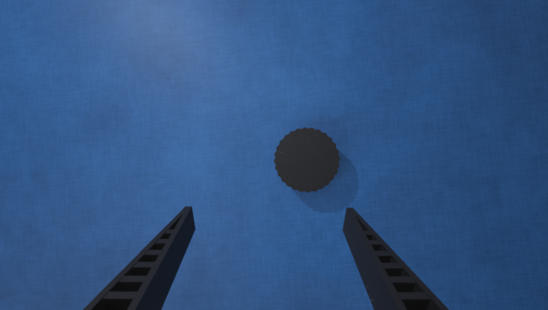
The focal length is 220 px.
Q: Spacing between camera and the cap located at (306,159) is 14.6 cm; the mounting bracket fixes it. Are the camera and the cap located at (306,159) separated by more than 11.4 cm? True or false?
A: true
